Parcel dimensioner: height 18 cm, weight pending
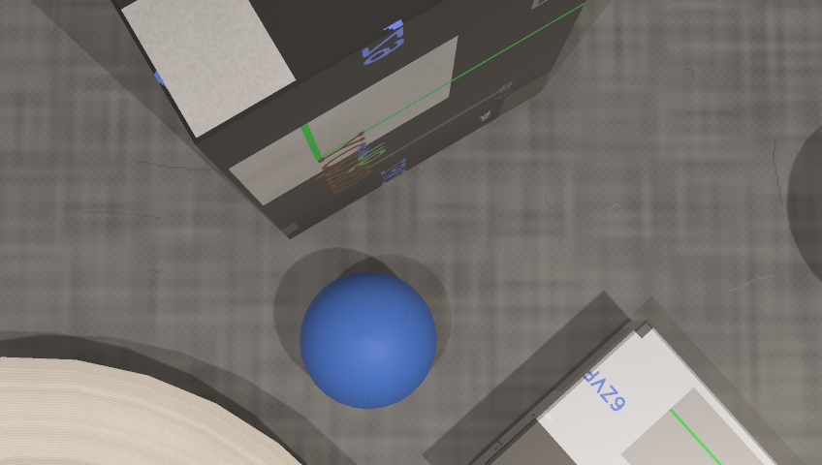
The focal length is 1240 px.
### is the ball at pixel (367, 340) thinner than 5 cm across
yes

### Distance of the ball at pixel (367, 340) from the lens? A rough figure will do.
around 34 cm

